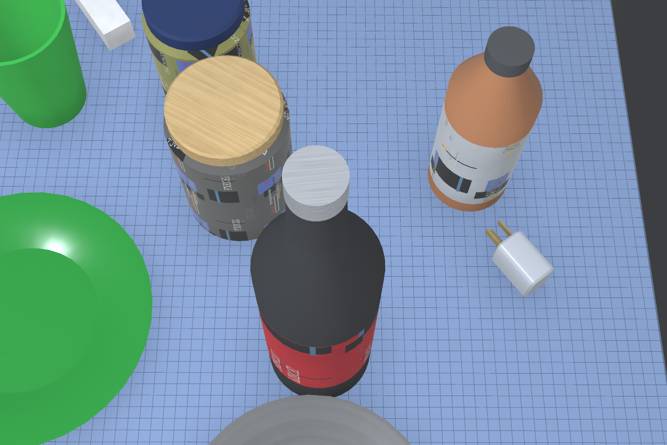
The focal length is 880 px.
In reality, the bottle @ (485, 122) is 6.3 cm wide.
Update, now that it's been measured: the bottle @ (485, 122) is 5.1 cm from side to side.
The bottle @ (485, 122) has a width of 5.1 cm.
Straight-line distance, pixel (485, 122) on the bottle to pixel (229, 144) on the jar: 13.7 cm.
